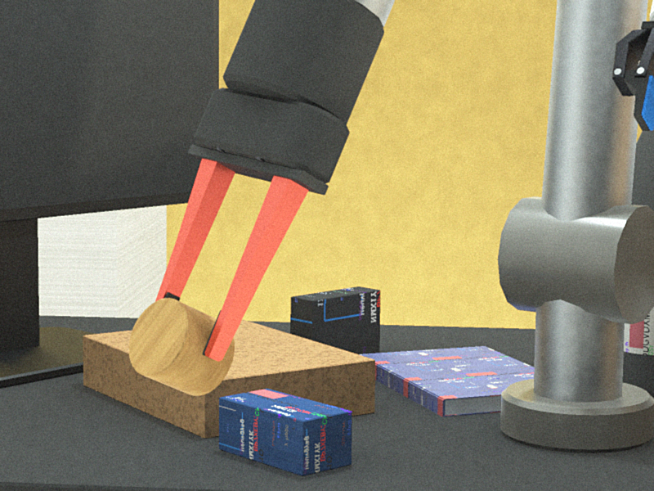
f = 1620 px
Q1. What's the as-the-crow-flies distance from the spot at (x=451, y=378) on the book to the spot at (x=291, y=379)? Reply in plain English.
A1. Roughly 18.3 centimeters in a straight line.

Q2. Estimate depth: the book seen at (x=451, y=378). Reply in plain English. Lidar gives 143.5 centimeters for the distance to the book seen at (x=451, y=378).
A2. The camera is 143.5 centimeters from the book seen at (x=451, y=378).

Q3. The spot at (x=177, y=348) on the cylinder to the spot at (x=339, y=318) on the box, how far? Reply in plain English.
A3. It comes to 68.8 centimeters.

